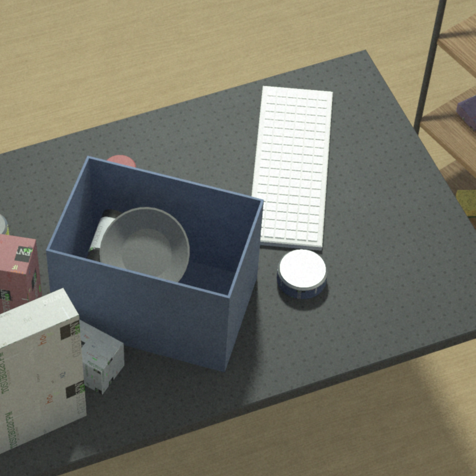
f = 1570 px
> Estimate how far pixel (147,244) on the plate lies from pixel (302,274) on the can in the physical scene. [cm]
About 28 cm
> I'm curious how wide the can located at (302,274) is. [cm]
About 8 cm
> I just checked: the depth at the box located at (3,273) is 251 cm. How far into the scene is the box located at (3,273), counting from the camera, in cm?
251 cm
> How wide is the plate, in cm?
About 14 cm
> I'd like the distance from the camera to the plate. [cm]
About 257 cm
